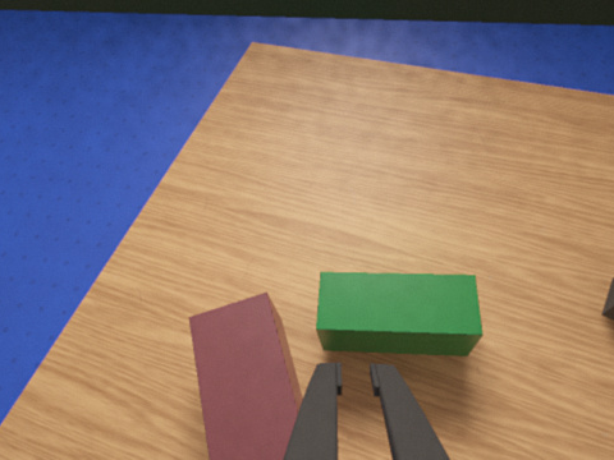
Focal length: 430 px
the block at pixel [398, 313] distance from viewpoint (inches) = 8.7
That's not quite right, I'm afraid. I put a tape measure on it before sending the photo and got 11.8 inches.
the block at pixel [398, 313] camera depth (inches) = 11.8
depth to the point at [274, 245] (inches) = 16
